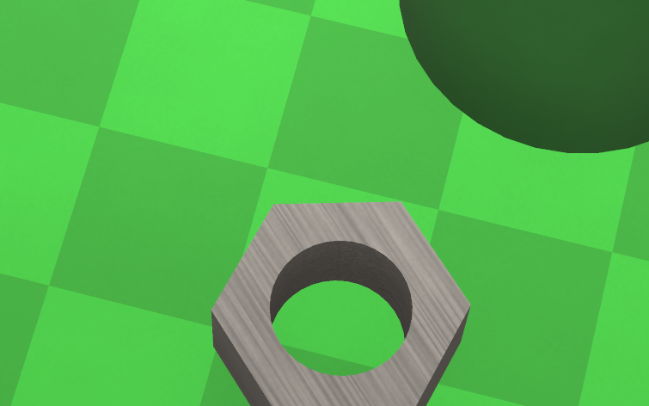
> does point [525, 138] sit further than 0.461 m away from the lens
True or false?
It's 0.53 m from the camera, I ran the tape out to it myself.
true
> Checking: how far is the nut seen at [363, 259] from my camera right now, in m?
0.503
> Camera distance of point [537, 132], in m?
0.524
